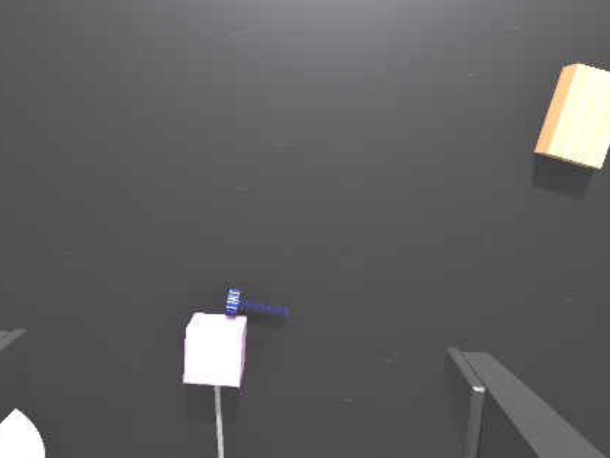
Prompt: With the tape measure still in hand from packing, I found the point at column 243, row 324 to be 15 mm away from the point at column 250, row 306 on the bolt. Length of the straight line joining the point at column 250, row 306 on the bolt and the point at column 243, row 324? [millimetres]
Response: 15 mm, going by the figure you gave.

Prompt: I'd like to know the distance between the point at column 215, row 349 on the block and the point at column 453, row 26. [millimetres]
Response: I get 285 mm.

